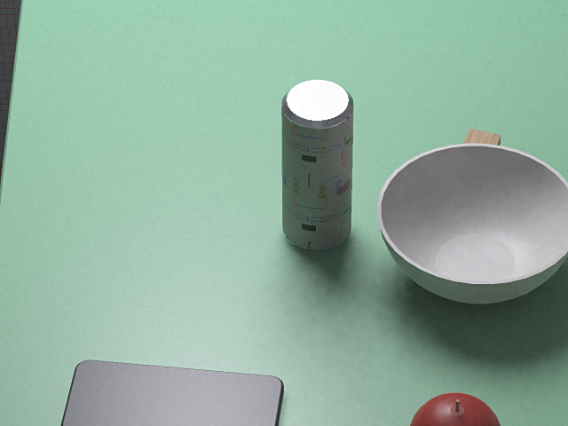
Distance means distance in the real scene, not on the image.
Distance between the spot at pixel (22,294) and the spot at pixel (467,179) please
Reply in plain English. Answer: ~0.35 m
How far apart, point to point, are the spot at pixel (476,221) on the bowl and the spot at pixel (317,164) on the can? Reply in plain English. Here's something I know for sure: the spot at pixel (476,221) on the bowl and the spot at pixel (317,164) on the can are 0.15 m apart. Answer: I get 0.15 m.
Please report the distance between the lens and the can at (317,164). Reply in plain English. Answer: 1.74 m.
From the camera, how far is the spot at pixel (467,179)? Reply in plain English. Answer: The camera is 1.82 m from the spot at pixel (467,179).
